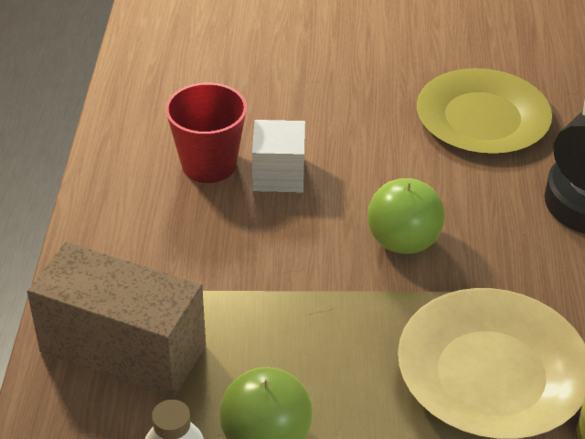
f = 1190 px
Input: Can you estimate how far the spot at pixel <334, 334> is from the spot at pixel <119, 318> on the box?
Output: 22.6 centimeters
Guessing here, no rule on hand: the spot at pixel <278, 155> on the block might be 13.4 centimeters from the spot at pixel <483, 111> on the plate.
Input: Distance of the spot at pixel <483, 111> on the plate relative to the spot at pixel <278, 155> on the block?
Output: 28.8 centimeters
